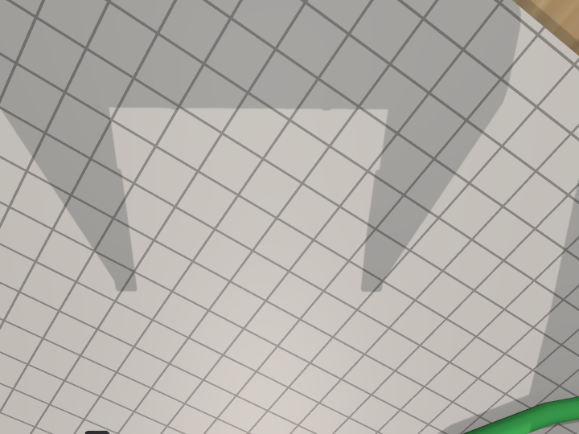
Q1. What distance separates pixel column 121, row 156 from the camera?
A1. Approx. 13 cm.

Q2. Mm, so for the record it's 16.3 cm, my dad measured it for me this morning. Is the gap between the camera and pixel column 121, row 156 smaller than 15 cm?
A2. No.

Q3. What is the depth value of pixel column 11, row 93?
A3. Approx. 15.4 cm.

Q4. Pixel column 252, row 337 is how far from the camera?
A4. Approx. 19.5 cm.

